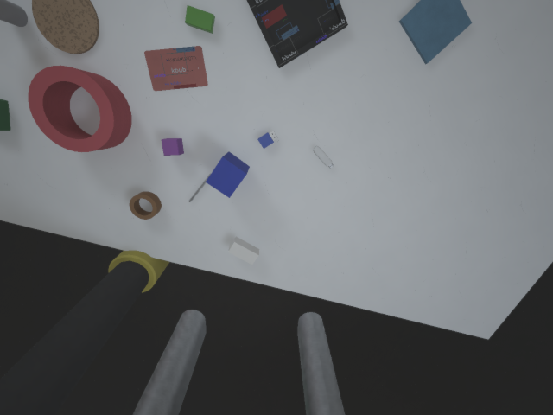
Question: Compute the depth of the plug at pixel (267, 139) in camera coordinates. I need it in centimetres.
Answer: approx. 39cm

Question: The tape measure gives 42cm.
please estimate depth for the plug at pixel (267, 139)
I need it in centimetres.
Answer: 42cm

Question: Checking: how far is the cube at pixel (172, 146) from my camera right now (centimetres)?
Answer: approx. 40cm

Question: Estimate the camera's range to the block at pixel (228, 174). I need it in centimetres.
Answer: approx. 38cm

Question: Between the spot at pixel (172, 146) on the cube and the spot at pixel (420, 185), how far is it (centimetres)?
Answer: approx. 47cm

